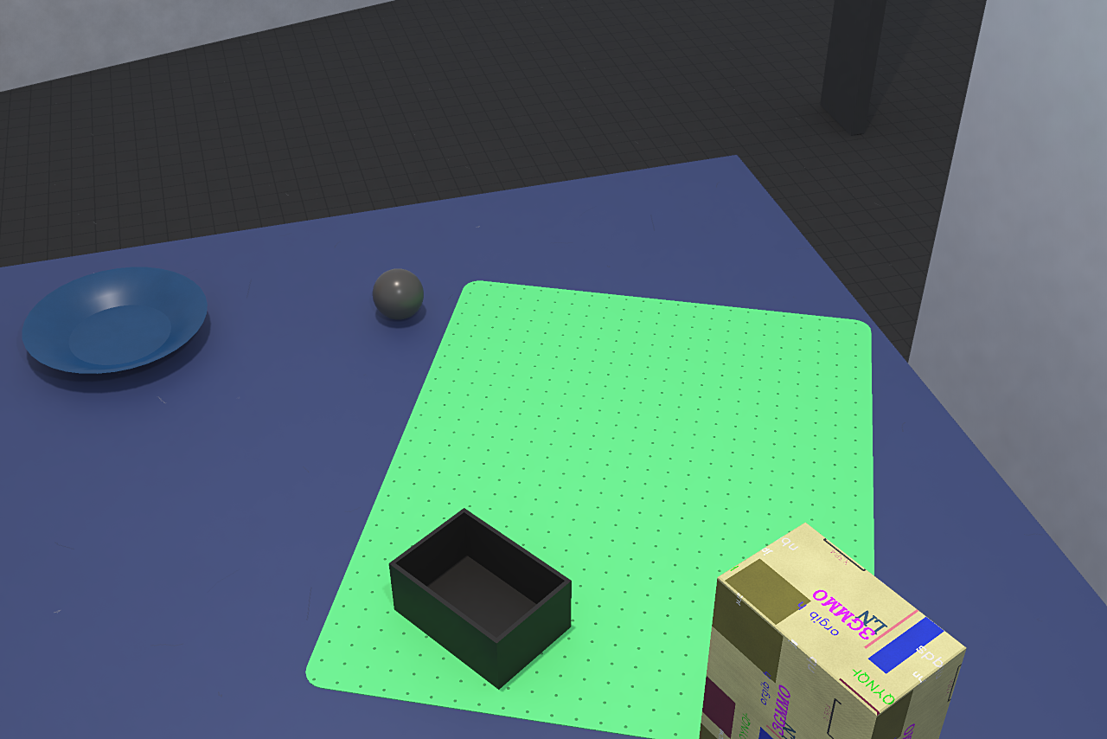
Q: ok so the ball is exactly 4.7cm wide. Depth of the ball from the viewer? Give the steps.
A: Real size = 4.7 cm (as stated)
Opposite edges: (373, 293), (423, 293)
Apparent size = 423 - 373 = 50 px
Focal length ≈ 1290 px
Depth = focal length × real size / apparent size = 1290 × 4.7 / 50 = 121.3 cm
